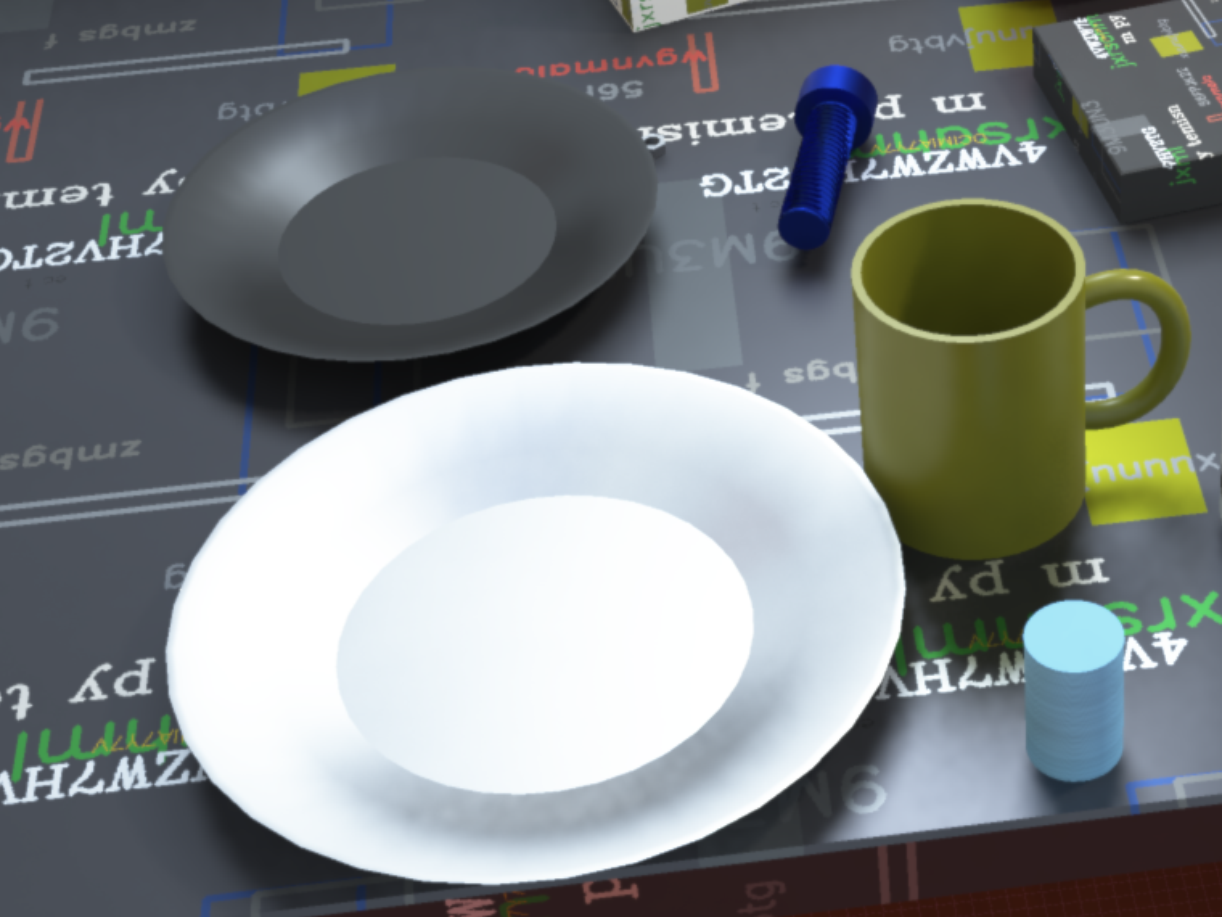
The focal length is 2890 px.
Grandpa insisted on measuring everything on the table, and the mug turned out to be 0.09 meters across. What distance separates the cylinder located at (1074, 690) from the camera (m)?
~0.681 metres.

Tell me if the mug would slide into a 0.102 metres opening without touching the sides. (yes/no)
Yes.

